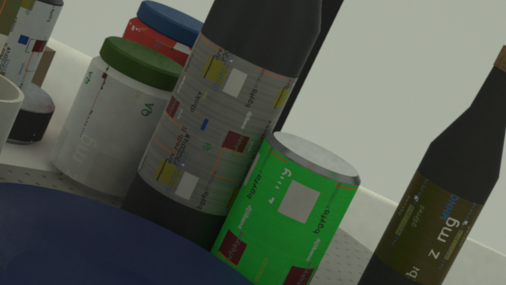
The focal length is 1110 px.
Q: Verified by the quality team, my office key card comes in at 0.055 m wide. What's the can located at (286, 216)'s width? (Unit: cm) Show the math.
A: Depth ≈ 77.2 cm
Opposite edges: (236, 196), (329, 243)
Apparent span = sqrt((329 - 236)^2 + (243 - 196)^2) = 104 px
Real span = depth * apparent span / focal length = 77.2 * 104 / 1110 = 7.2 cm
